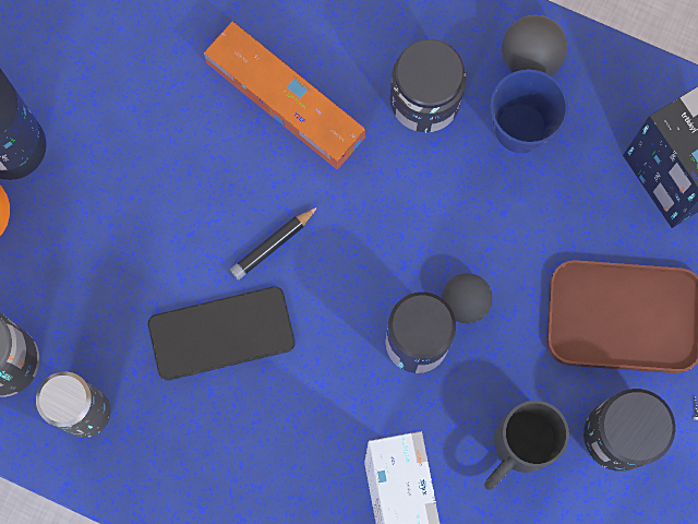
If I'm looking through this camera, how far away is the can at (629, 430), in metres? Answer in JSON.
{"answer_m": 1.51}
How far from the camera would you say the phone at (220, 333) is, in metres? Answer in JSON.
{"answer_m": 1.63}
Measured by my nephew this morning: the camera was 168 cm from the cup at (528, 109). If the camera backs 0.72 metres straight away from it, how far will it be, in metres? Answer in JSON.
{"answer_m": 2.4}
